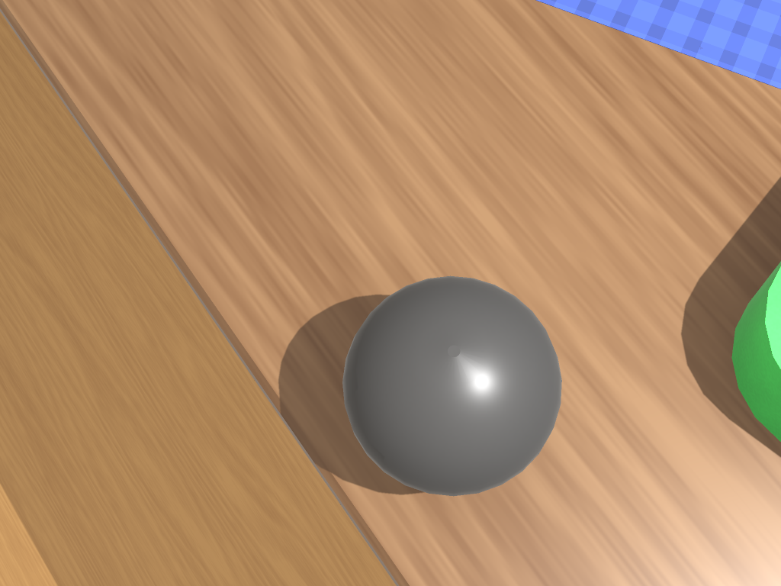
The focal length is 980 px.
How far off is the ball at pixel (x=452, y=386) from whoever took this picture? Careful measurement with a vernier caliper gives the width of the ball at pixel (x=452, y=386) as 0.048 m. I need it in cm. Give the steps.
True size ≈ 4.8 cm (as stated)
Opposite edges: (349, 420), (555, 351)
Size in pixels = √((555 - 349)² + (420 - 351)²) = 217 px
Depth = focal length · true size / size in pixels = 980 · 4.8 / 217 = 21.7 cm
